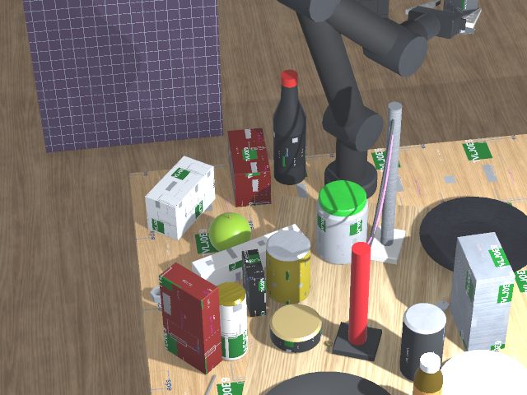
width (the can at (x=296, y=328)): 0.08 m
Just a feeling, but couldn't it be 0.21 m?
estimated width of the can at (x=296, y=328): 0.08 m
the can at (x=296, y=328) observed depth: 2.2 m
